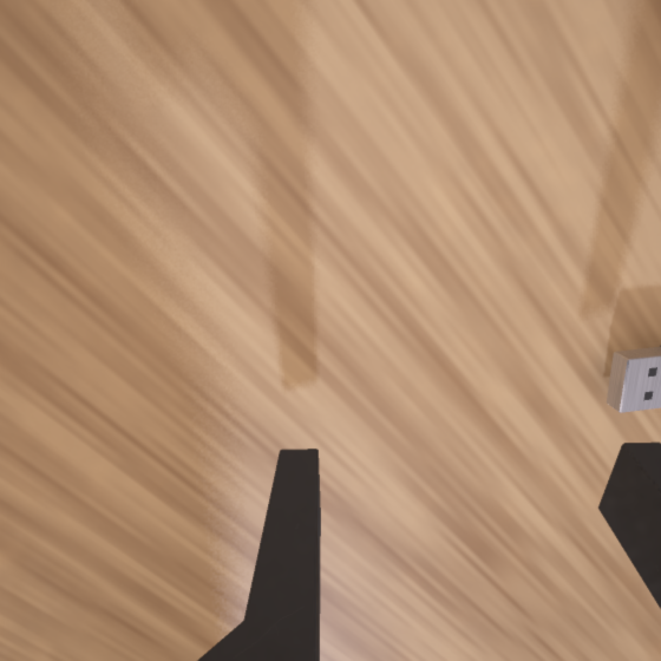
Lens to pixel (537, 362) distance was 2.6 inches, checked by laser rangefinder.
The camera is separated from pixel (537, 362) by 2.6 inches.
